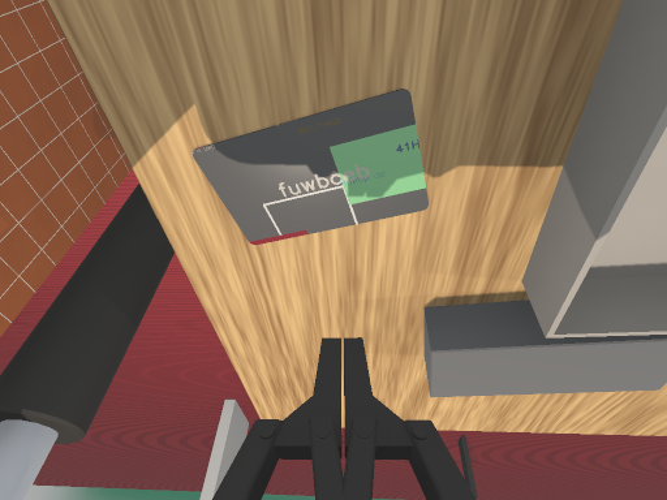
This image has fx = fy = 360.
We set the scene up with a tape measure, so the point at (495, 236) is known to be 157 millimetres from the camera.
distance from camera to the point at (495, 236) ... 157 millimetres.
